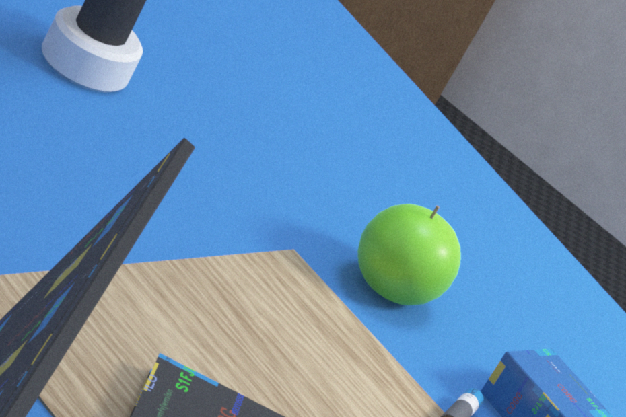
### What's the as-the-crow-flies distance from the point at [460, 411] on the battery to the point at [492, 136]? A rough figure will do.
Around 2.8 m.

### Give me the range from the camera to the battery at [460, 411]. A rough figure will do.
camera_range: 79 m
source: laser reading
I think there's been a mix-up: it looks like 1.4 m, not 79 m.

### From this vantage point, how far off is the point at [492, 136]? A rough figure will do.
Around 4.2 m.

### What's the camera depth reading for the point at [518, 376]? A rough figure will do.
Around 1.5 m.

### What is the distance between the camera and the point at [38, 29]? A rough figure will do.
Around 1.6 m.

